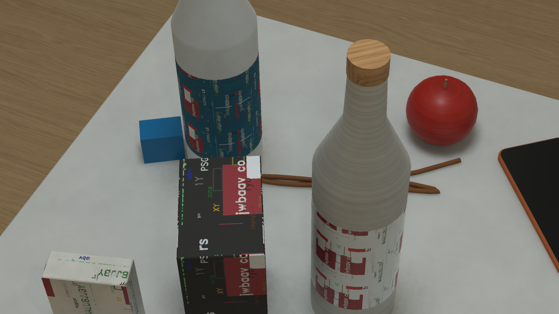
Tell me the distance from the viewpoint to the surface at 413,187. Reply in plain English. It's roughly 39.7 inches from the lens.
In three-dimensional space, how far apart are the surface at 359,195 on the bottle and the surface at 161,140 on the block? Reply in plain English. It comes to 12.3 inches.
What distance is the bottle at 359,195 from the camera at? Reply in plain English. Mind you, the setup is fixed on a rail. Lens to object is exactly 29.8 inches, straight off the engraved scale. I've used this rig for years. It's 29.8 inches away.
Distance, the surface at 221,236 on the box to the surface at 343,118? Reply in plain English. Straight line: 5.2 inches.
